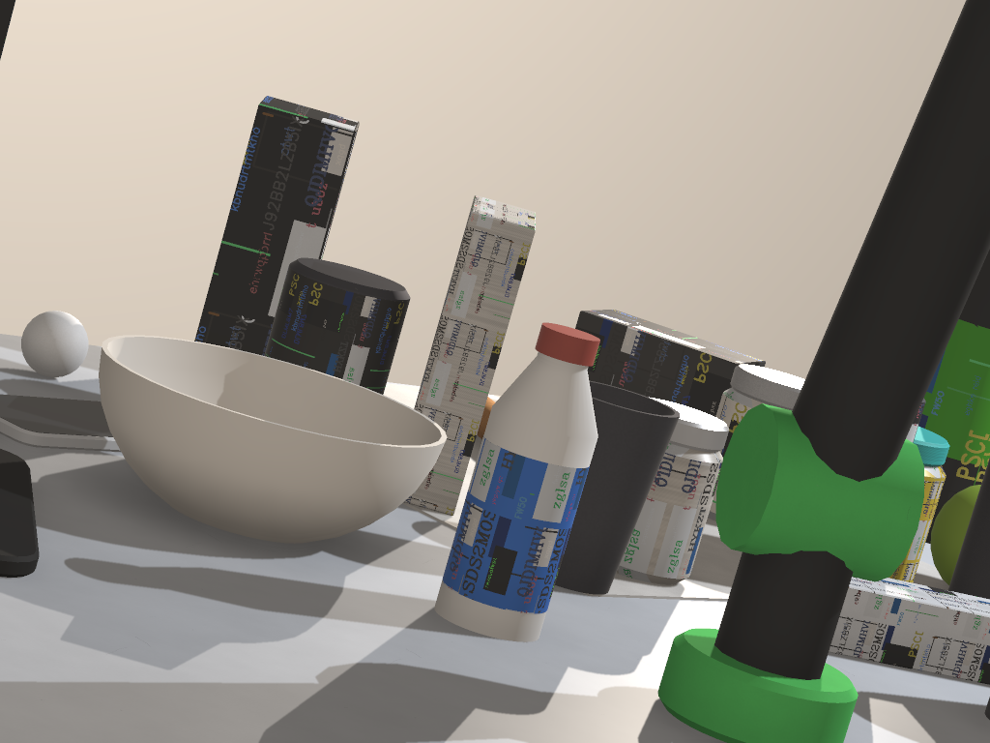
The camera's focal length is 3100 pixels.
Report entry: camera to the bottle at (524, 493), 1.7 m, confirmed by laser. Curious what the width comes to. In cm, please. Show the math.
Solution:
Depth = 170.0 cm (your figure)
Edges: (474, 466), (580, 496)
Apparent size = sqrt((580 - 474)**2 + (496 - 466)**2) = 110 px
Physical size = depth * apparent size / focal length = 170.0 * 110 / 3100 = 6.0 cm
